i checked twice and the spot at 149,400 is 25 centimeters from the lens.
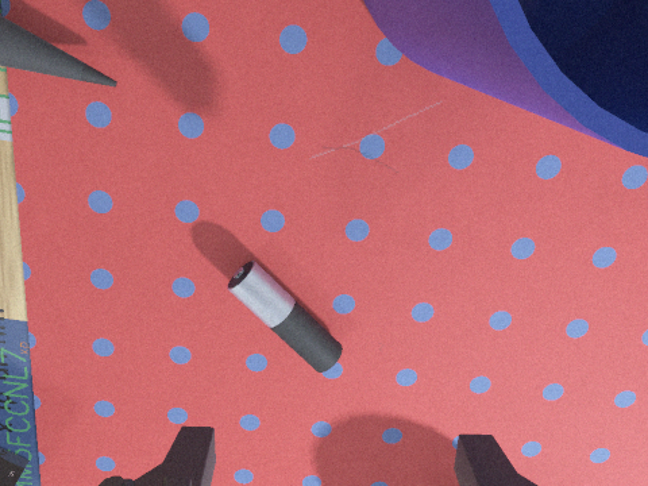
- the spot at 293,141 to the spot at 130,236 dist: 7.8 centimeters
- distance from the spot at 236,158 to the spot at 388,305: 9.1 centimeters
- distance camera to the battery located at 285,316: 21.9 centimeters
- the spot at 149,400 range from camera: 25 centimeters
